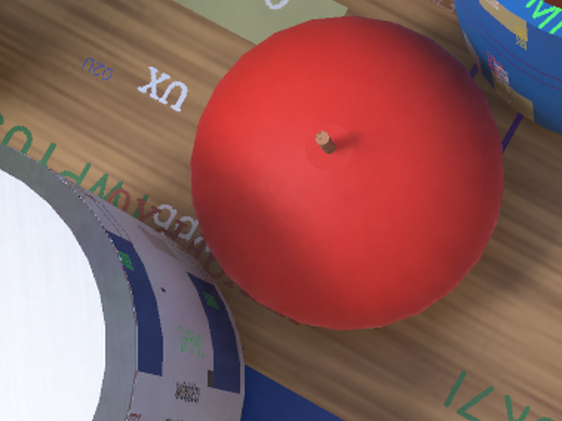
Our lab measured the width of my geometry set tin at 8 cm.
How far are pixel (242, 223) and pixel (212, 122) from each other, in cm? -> approx. 2.2 cm
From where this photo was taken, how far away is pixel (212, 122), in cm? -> approx. 35.5 cm
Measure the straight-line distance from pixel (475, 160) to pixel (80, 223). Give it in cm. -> approx. 8.9 cm
